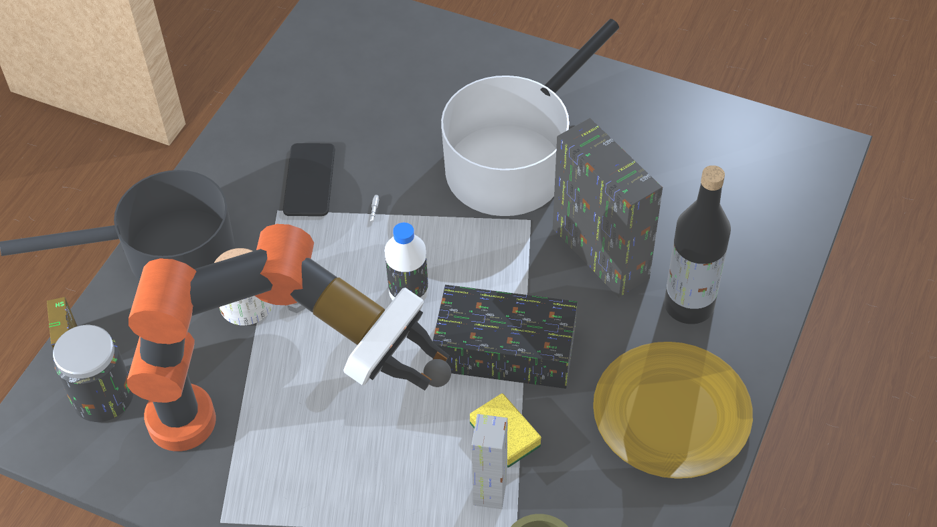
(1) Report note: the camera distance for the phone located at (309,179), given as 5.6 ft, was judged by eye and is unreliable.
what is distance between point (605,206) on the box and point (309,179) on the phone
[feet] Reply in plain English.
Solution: The distance from point (605,206) on the box to point (309,179) on the phone is 1.7 ft.
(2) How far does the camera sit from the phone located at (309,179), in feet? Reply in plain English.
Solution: The distance between the lens and the phone located at (309,179) is 7.5 ft.
